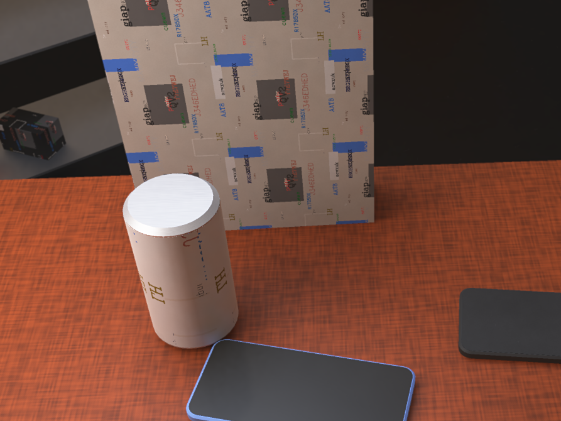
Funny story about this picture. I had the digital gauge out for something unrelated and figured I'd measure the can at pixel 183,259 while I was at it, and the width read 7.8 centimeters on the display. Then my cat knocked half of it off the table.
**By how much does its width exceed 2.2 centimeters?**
5.6 centimeters

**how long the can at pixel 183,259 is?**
roughly 16.2 centimeters

